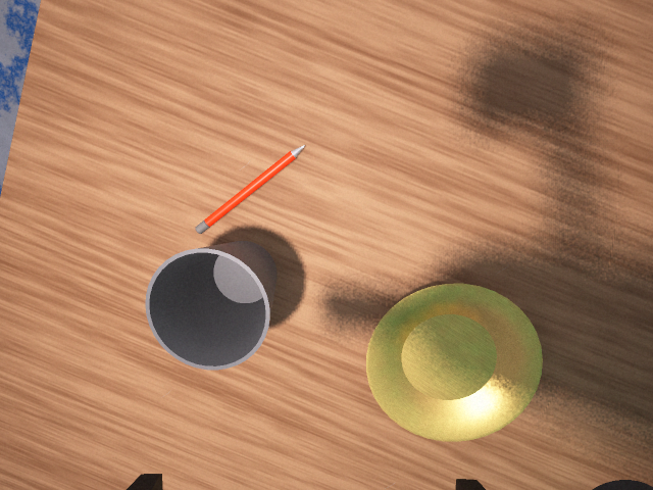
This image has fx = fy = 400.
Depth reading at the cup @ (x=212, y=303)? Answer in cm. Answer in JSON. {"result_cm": 36.1}
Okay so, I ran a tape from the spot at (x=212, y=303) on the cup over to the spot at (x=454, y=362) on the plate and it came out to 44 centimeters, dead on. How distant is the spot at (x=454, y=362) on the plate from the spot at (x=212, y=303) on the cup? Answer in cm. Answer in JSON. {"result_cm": 44}
